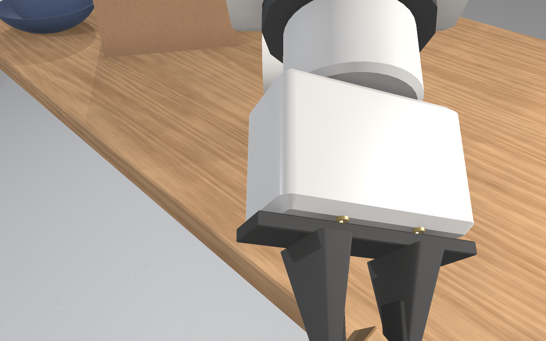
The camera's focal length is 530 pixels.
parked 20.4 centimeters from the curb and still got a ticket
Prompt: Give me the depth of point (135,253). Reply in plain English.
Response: The z-distance from the camera to point (135,253) is 156 centimeters.

